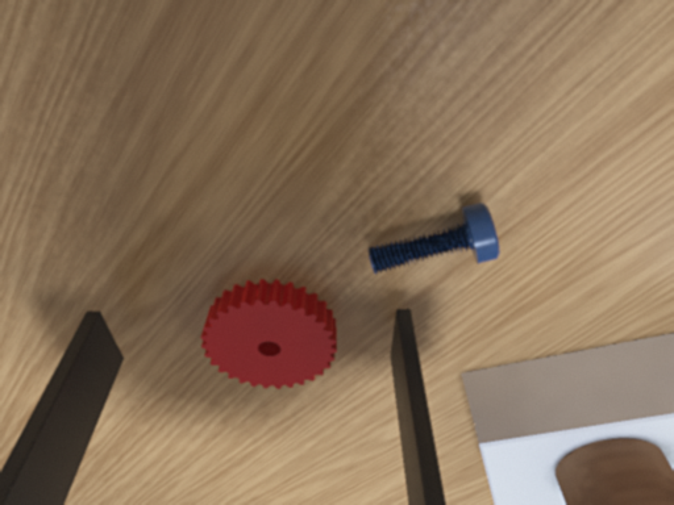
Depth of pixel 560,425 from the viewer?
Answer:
14 cm.
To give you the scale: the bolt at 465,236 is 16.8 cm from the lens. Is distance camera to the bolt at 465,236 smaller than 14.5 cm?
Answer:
No.
